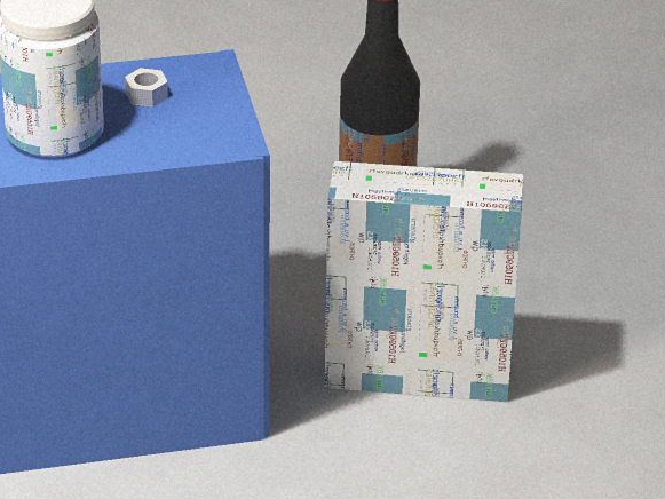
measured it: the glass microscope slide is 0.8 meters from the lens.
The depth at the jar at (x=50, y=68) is 2 meters.
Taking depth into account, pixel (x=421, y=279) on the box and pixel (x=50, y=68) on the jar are 0.4 meters apart.
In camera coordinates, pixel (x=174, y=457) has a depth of 2.2 meters.
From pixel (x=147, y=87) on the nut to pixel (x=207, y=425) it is 0.3 meters.
